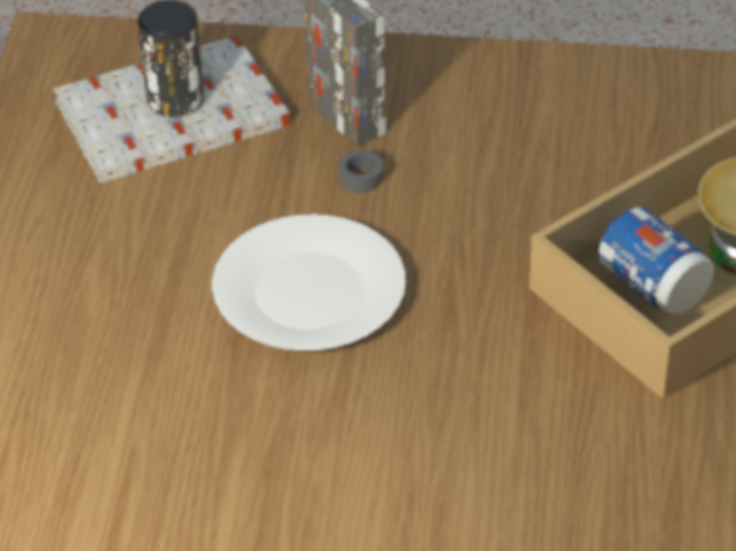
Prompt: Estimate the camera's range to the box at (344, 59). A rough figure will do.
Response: Around 2.4 m

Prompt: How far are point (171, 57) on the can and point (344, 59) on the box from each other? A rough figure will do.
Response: Around 0.2 m

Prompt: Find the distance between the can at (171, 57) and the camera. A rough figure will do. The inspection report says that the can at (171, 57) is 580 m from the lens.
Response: Roughly 2.4 m. The 580 m figure must have the wrong number or unit.

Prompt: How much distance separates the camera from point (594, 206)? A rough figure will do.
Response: Around 2.3 m

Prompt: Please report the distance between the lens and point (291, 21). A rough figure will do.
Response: Around 4 m

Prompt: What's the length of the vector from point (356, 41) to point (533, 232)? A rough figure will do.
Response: Around 0.3 m

